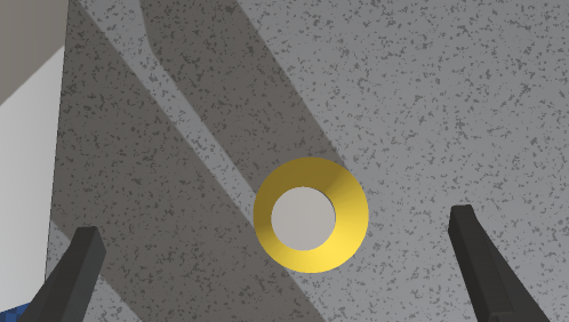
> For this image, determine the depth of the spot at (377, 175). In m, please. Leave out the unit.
0.401
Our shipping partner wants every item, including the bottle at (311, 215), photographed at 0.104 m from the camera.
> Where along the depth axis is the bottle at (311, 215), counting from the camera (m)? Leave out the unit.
0.267
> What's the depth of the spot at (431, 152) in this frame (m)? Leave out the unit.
0.397
